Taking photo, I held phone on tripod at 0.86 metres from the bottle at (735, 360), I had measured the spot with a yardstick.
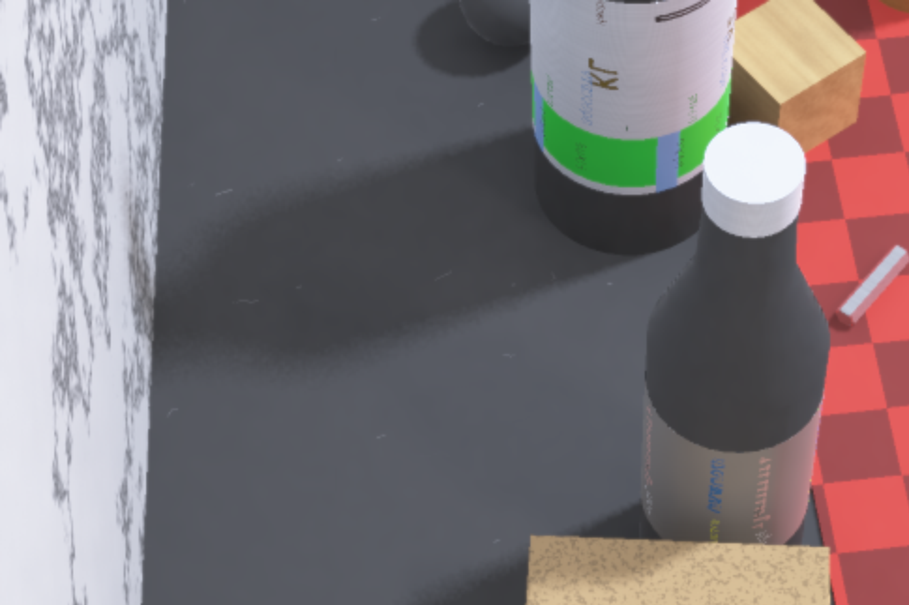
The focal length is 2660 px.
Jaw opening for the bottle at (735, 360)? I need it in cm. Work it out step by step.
Distance: about 86.0 cm (your figure)
Edges: (647, 329), (828, 337)
Span in the image = sqrt((828 - 647)^2 + (337 - 329)^2) = 181 px
Real span = distance * span in the image / focal length = 86.0 * 181 / 2660 = 5.9 cm
